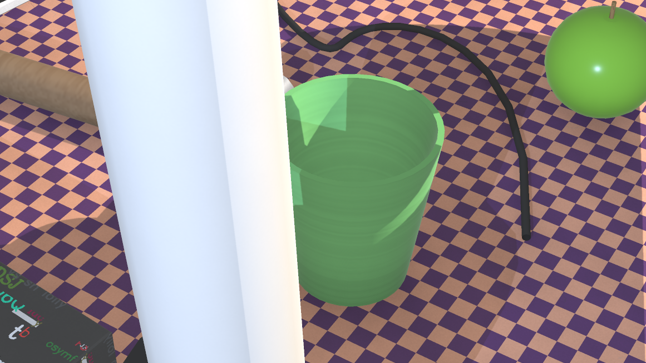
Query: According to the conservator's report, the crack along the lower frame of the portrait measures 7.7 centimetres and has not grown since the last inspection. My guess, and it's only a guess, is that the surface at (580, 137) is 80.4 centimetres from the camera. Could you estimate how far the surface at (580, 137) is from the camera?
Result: Approximately 69.1 centimetres.
